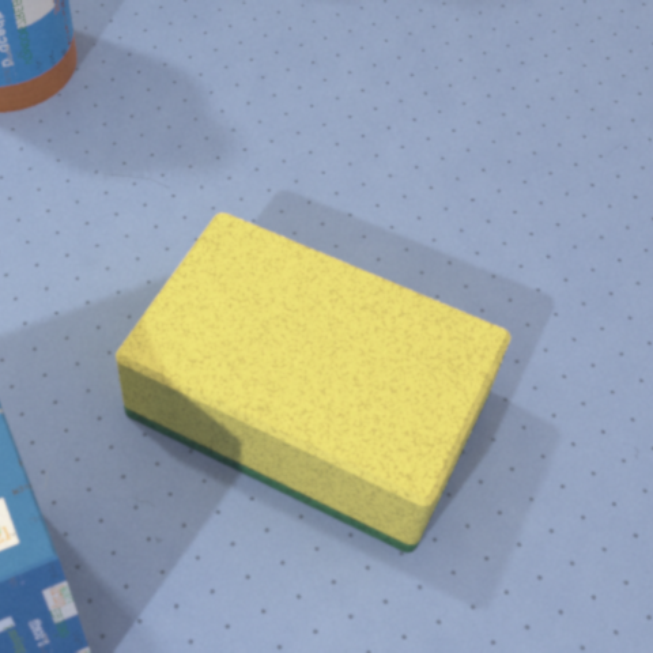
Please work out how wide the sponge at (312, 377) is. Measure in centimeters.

Approximately 7.9 cm

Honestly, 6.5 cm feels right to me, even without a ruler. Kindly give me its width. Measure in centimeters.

Approximately 7.9 cm

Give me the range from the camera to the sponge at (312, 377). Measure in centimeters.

Approximately 34.4 cm

